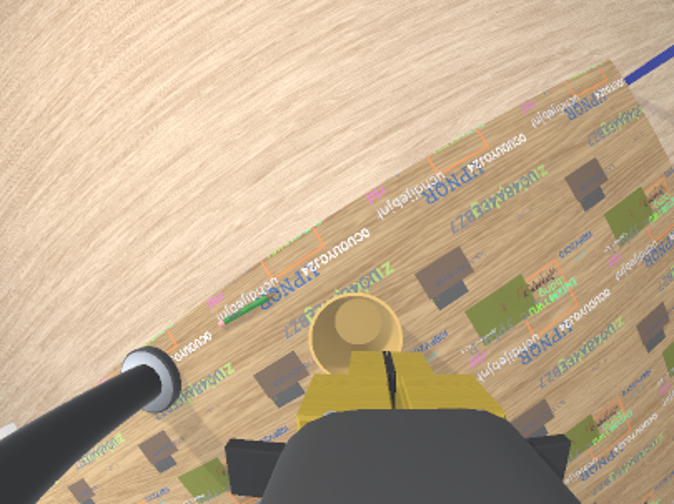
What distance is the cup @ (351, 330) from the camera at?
Roughly 44.5 cm from the viewpoint.
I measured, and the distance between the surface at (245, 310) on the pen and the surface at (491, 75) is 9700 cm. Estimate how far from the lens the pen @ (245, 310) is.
The pen @ (245, 310) sits about 45.2 cm away.
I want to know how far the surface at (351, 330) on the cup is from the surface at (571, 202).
Looks like 32.2 cm.
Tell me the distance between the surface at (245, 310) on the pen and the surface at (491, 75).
9700 cm can't be right. It looks like about 134.3 cm.
